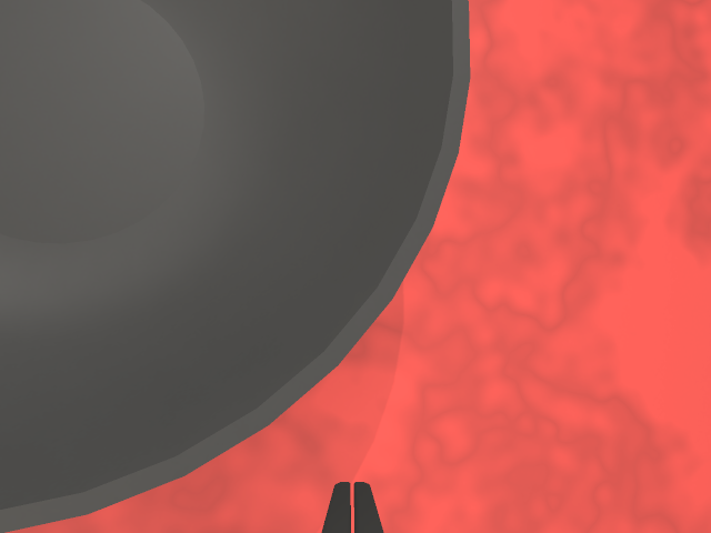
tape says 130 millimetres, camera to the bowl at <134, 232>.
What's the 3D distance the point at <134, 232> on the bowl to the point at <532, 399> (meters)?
Around 0.105 m
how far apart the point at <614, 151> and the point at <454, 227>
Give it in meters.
Around 0.052 m
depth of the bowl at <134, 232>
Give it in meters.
0.13 m
